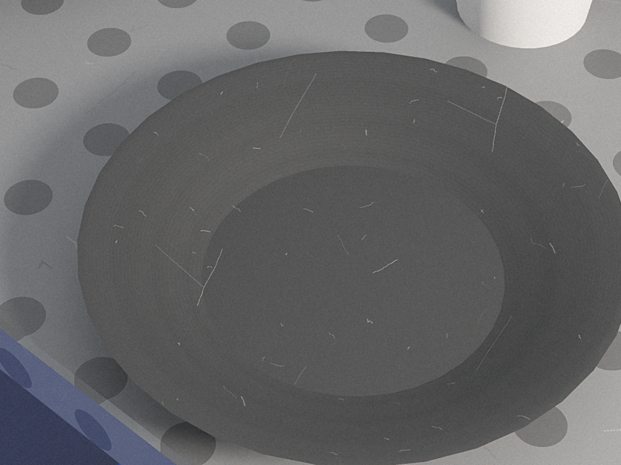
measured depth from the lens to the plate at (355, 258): 47.3 cm
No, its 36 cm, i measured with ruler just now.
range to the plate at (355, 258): 36 cm
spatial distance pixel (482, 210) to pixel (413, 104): 3.5 cm
